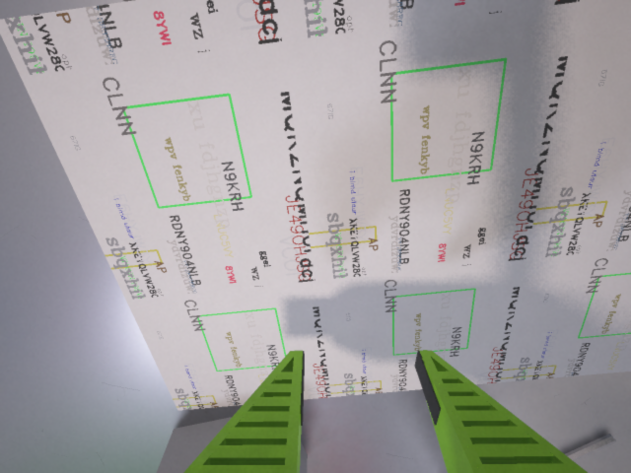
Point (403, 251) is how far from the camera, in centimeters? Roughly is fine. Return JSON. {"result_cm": 15}
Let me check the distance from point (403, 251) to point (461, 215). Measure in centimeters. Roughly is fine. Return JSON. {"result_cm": 3}
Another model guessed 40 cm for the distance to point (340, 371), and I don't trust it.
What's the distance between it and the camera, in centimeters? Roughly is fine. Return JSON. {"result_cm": 19}
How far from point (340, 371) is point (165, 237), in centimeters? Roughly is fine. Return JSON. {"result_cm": 12}
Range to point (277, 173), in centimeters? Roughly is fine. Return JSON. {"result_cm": 14}
